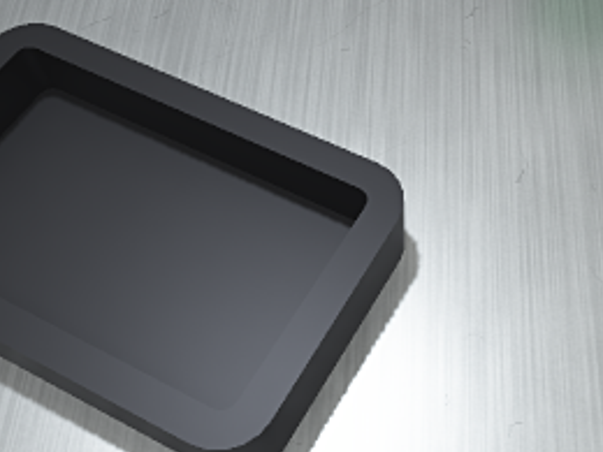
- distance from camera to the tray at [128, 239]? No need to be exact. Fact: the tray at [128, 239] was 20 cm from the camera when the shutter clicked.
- 20 cm
